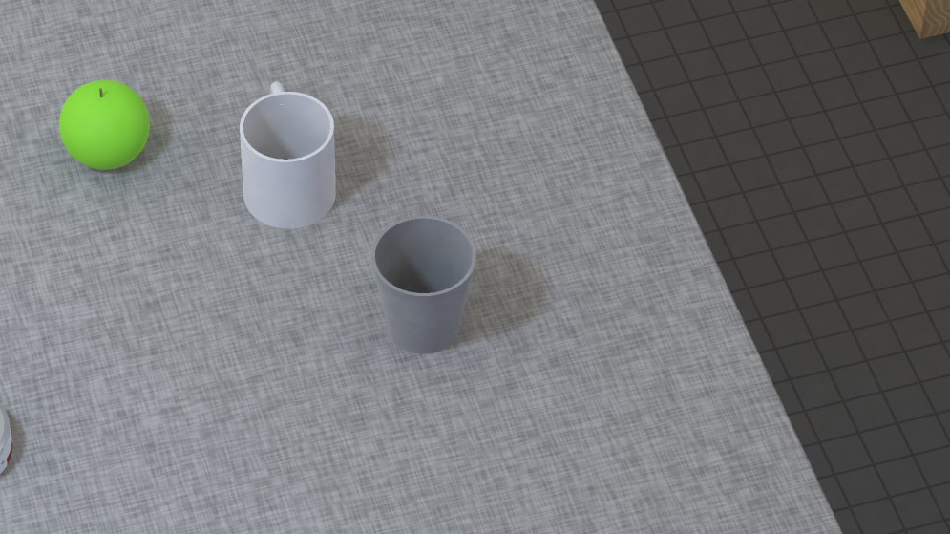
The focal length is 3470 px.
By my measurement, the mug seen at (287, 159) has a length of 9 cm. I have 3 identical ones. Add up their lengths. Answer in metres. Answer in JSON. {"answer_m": 0.27}
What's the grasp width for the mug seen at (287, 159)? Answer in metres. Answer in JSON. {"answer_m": 0.06}
